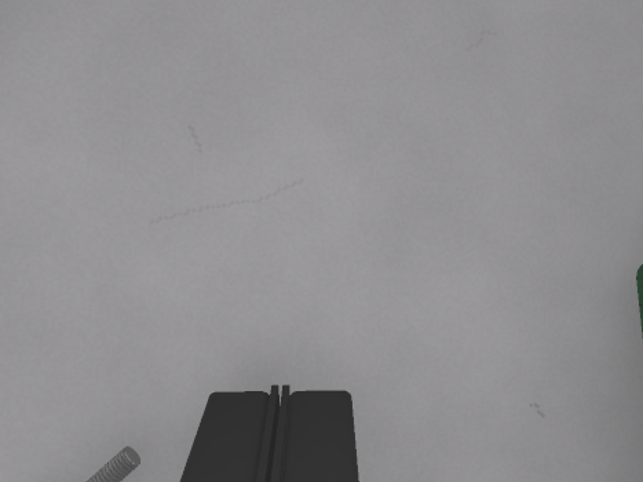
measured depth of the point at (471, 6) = 0.099 m.
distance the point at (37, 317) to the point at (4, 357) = 0.008 m.
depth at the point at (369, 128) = 0.093 m.
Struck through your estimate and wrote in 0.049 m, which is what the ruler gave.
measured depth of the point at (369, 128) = 0.049 m.
